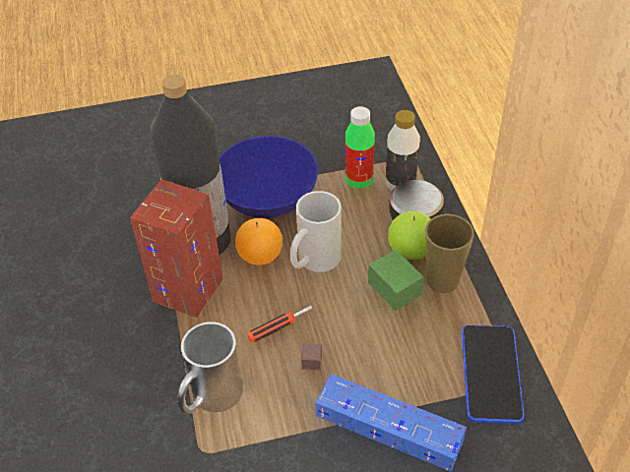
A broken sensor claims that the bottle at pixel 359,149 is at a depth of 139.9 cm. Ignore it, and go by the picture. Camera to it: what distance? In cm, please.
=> 134.9 centimeters.
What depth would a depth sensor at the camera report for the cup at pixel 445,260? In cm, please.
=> 119.6 centimeters.
